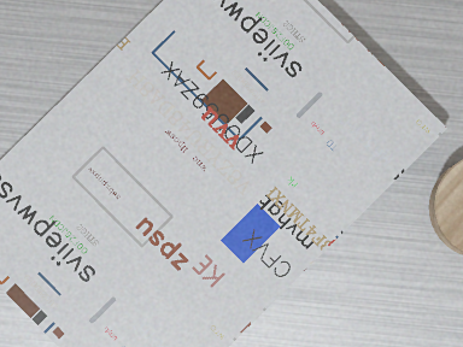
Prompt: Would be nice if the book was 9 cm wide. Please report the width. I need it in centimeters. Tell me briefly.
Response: The true width of the book is 12.4 cm.

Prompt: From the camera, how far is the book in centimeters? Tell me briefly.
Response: Seen from the camera, the book lies at a depth of 49.8 cm.

